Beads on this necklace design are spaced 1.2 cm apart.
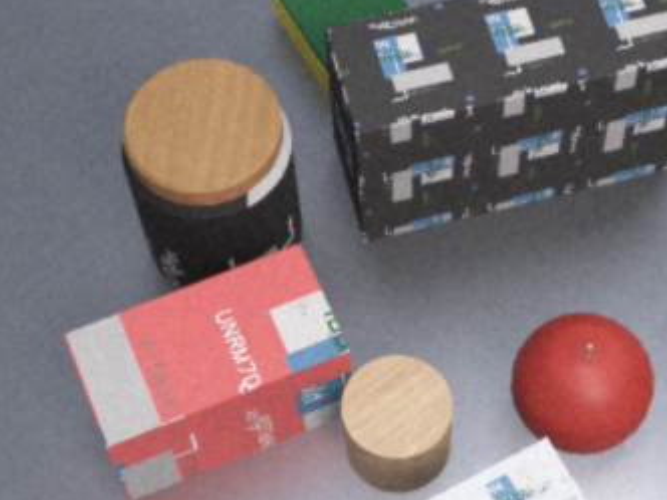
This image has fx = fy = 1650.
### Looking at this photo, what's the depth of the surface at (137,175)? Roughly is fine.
77 cm

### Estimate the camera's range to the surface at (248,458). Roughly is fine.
81 cm

